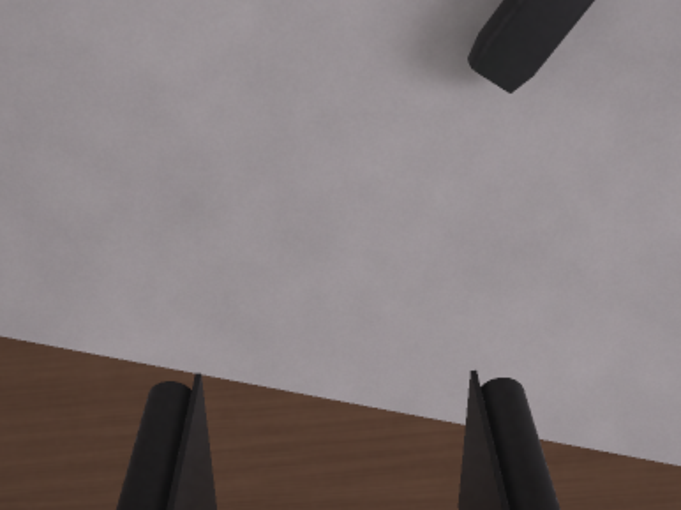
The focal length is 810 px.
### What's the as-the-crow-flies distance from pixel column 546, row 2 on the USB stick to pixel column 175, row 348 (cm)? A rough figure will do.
14

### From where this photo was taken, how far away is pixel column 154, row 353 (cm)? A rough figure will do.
23

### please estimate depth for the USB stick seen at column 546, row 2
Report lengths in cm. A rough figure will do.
17

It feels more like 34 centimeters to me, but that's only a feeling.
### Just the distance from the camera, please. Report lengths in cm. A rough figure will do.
17

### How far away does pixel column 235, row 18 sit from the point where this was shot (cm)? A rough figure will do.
18

